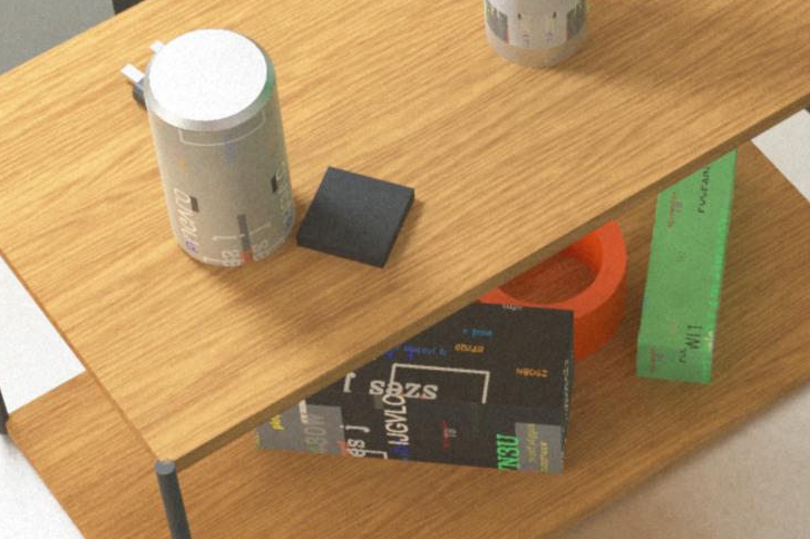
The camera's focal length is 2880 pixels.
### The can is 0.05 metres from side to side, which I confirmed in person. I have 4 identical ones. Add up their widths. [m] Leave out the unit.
0.2

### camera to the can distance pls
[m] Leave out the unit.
1.1

